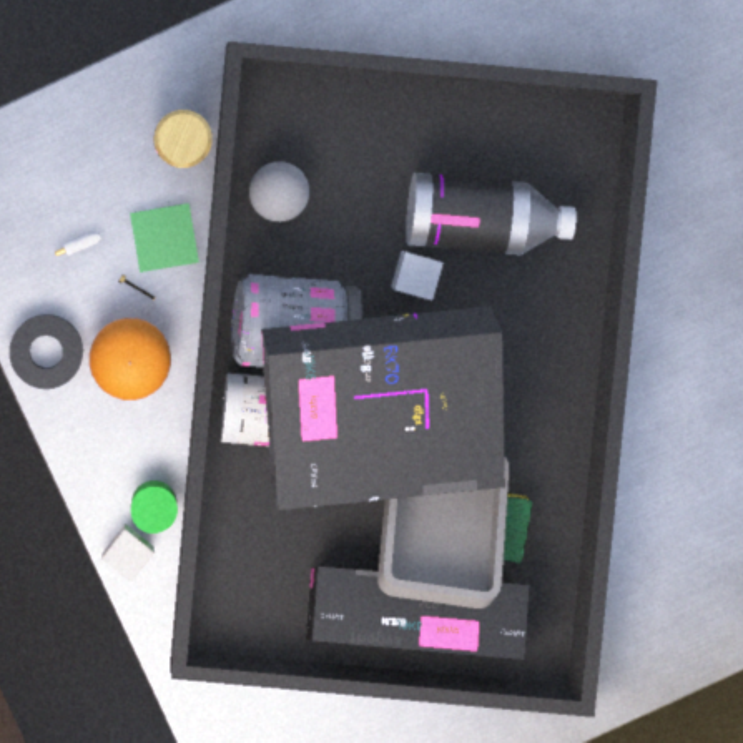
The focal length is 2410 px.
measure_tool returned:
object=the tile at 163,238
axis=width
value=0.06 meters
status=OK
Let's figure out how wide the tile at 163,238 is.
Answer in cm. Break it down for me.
Actual span ≈ 6.0 cm (given)
So the width is 6.0 cm.
